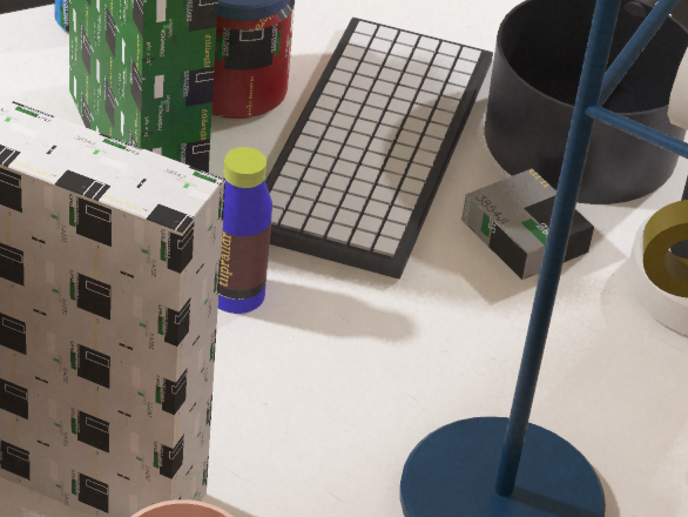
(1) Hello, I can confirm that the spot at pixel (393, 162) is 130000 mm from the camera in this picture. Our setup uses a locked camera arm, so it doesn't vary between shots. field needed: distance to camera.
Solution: I think there's been a mix-up: it looks like 1612 mm, not 130000 mm.
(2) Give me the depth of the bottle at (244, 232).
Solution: The depth is 1437 mm.
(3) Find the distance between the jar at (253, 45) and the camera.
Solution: The camera is 1607 mm from the jar at (253, 45).
